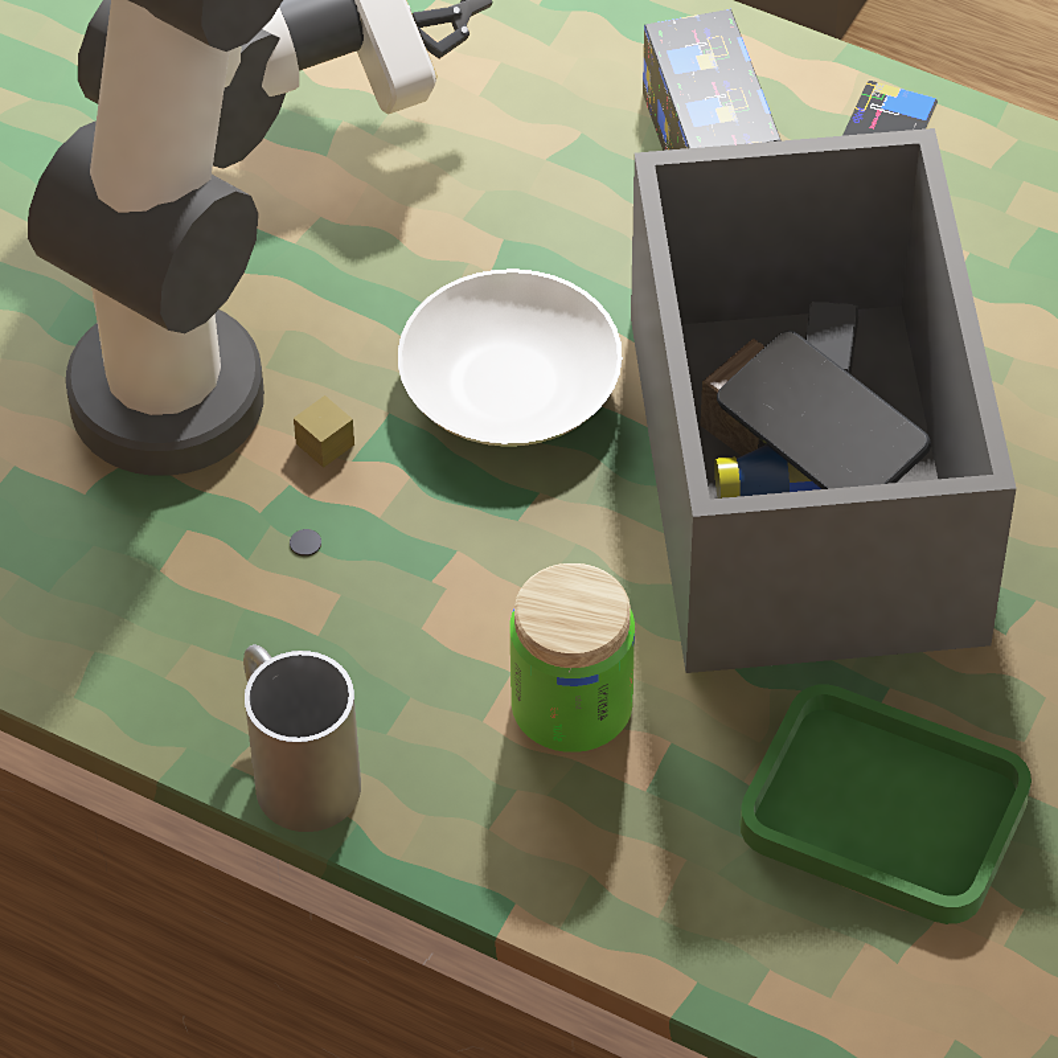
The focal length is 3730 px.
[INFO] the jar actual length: 0.4 ft
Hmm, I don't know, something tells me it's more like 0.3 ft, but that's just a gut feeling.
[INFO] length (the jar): 0.4 ft
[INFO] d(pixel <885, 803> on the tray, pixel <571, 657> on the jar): 0.7 ft
